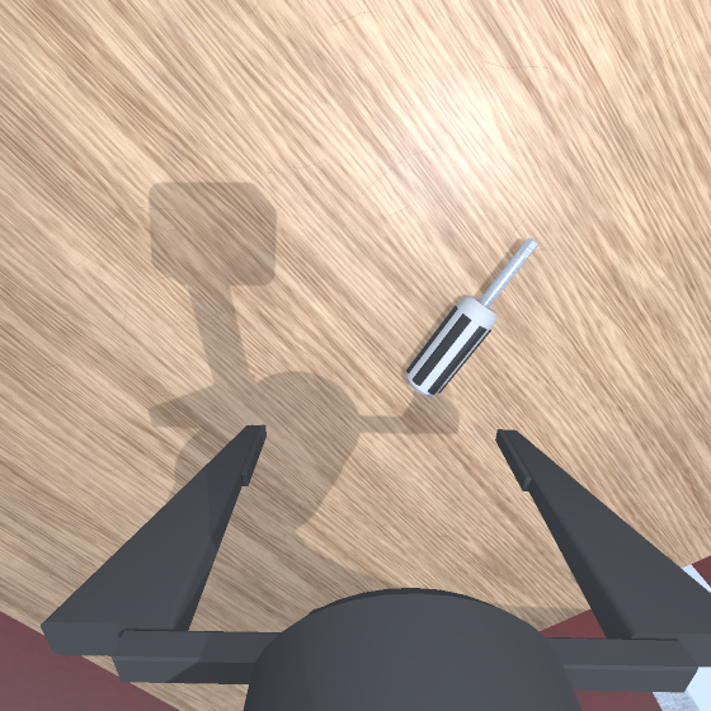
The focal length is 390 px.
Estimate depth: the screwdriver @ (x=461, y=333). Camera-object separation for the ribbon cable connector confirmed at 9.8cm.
Somewhere near 22.9cm.
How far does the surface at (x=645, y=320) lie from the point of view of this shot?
Approximately 24.7cm.
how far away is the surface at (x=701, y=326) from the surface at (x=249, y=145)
About 29.8cm.
